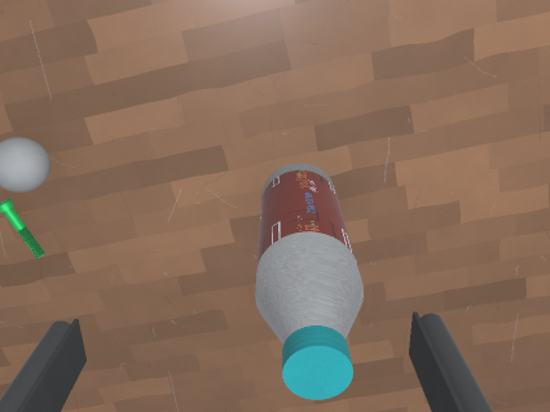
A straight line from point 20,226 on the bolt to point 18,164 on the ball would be 7 cm long.
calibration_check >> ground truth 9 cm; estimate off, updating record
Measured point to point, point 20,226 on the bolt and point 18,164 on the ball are 9 cm apart.
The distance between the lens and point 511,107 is 42 cm.
